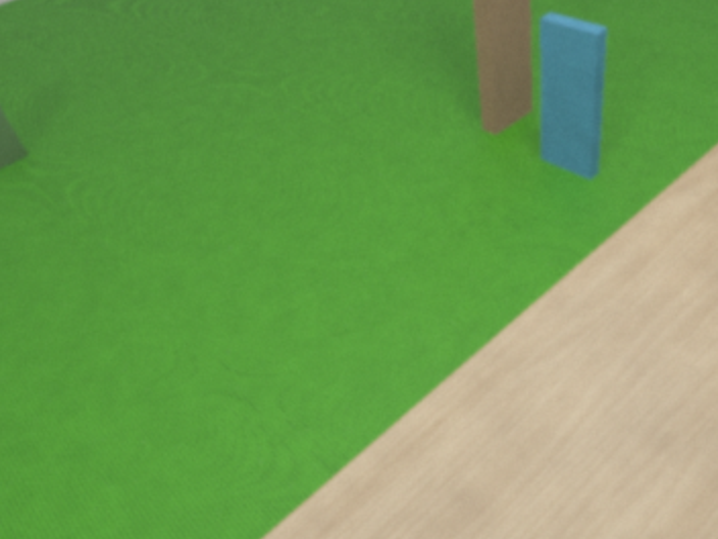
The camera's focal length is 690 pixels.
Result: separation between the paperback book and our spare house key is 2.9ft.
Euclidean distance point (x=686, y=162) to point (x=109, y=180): 6.1ft
